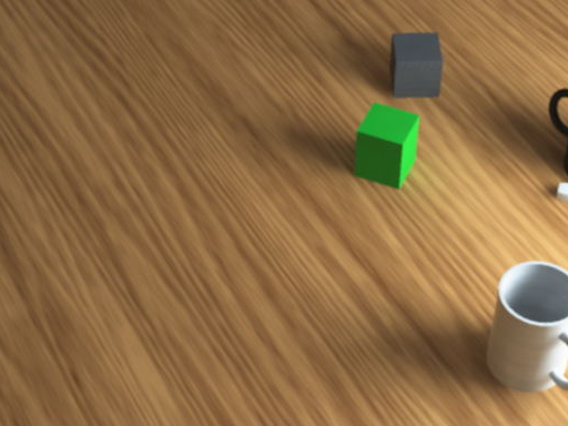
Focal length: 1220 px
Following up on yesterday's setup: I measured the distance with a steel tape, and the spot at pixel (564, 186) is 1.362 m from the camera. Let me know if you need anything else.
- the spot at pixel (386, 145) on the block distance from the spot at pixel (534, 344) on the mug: 0.311 m
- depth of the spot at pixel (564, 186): 1.362 m
